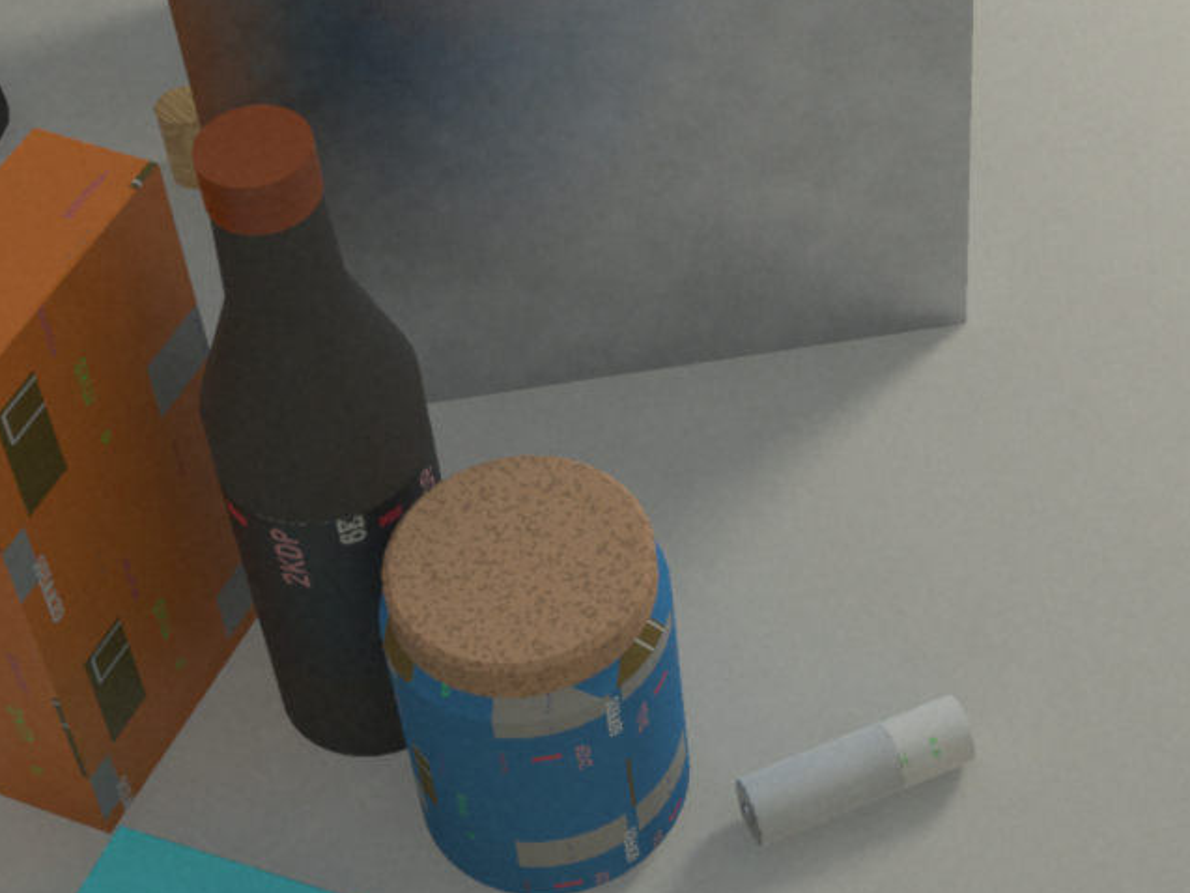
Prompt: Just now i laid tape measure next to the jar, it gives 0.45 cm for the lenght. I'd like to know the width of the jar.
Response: 7.6 cm.

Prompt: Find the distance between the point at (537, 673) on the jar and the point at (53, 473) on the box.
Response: 14 cm.

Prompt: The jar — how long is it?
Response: That 0.45 cm doesn't fit this picture. I'd estimate 13.1 cm.

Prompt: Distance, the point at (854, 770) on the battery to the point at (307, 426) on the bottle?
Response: 19.6 cm.

